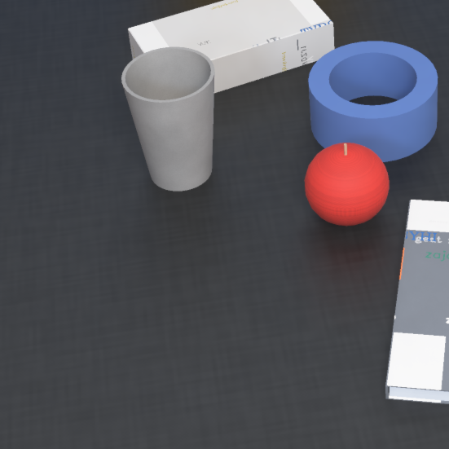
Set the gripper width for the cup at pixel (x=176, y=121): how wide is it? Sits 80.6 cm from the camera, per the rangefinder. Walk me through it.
Depth ≈ 80.6 cm (as stated)
Opposite edges: (133, 118), (213, 118)
Size in pixels = 213 − 133 = 80 px
Focal length ≈ 1320 px
Physical size = depth × size in pixels ÷ focal length = 80.6 × 80 ÷ 1320 = 4.9 cm
